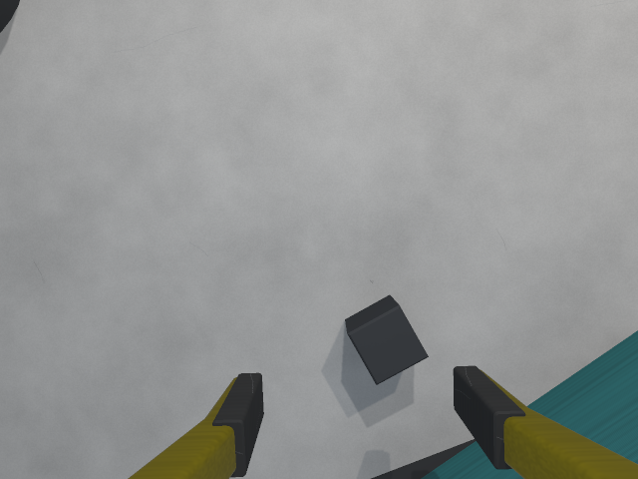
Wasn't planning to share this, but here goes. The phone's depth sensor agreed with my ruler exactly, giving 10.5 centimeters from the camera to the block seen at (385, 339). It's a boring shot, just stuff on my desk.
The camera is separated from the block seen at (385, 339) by 10.5 centimeters.
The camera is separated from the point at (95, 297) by 12.7 centimeters.
